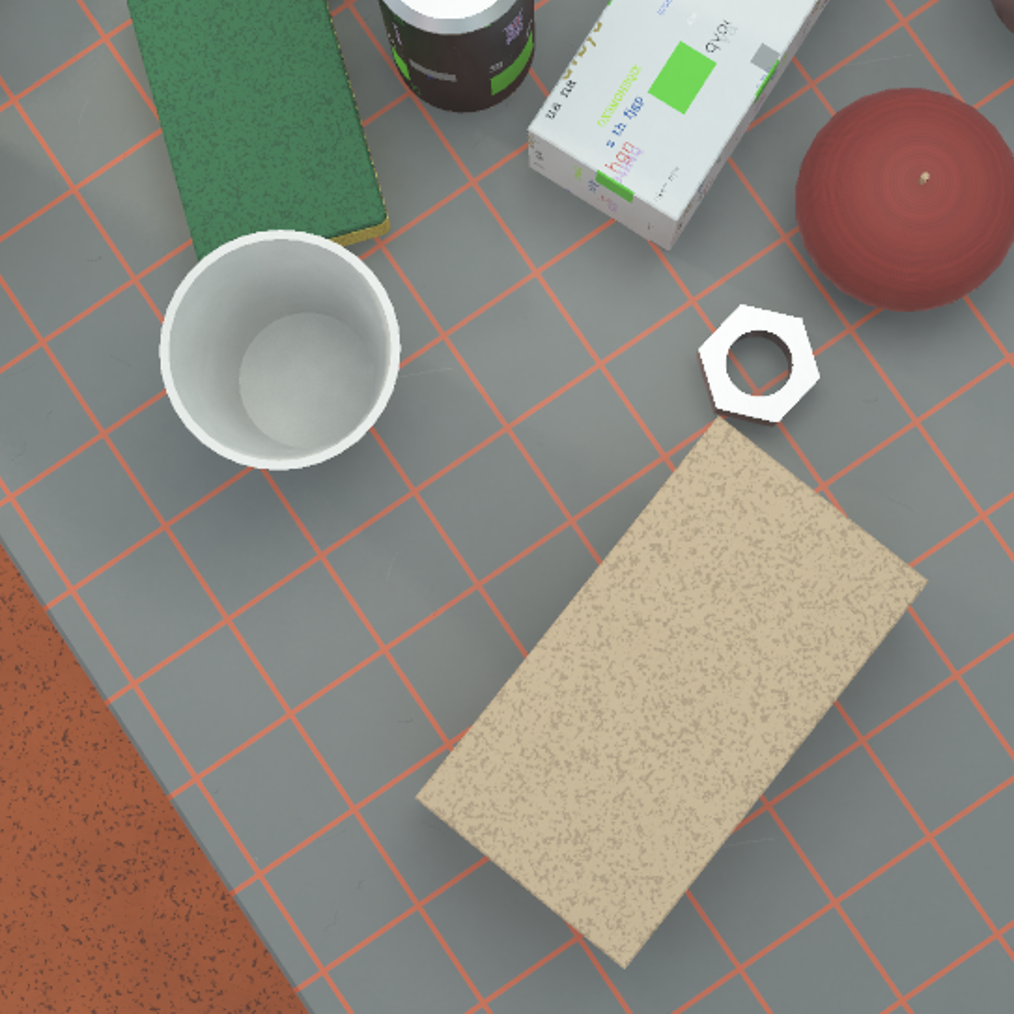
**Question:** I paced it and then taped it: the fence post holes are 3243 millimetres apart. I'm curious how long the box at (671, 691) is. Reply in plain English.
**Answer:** It measures roughly 161 millimetres.

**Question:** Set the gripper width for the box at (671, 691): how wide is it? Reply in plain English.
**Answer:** The box at (671, 691): about 87 millimetres.

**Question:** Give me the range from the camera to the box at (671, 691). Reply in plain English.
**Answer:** I'd say 890 millimetres.

